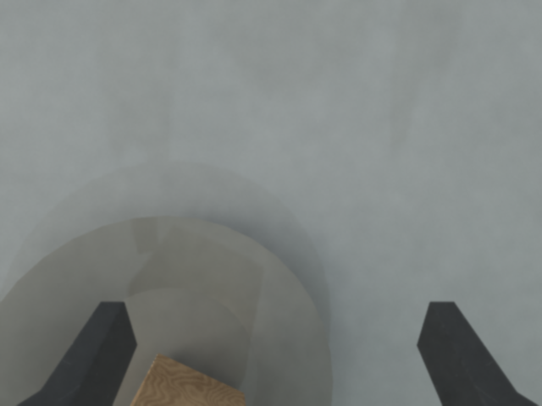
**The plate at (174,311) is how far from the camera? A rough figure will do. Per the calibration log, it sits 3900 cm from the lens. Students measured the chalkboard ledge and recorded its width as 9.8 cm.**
Roughly 15 cm. The 3900 cm figure must have the wrong number or unit.

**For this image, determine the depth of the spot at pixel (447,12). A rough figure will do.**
19 cm.

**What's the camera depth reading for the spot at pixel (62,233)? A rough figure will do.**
15 cm.

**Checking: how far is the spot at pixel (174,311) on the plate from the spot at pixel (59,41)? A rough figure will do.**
13 cm.

